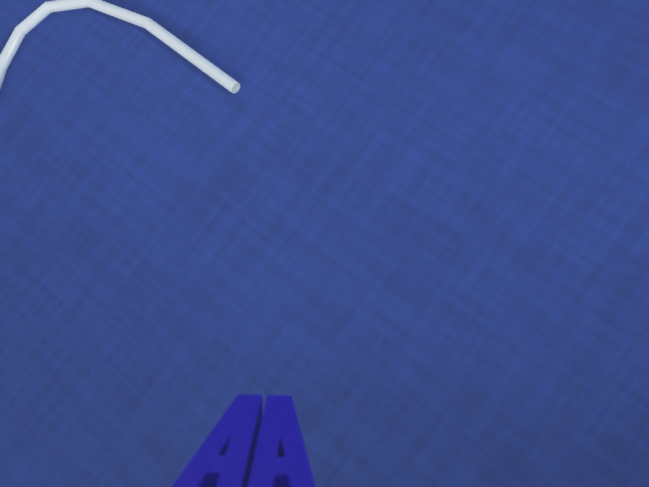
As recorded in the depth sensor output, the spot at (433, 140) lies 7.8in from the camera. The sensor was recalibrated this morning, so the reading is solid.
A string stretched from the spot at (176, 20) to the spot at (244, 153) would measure 2.7in.
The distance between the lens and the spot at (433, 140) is 7.8in.
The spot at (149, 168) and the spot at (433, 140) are 4.4in apart.
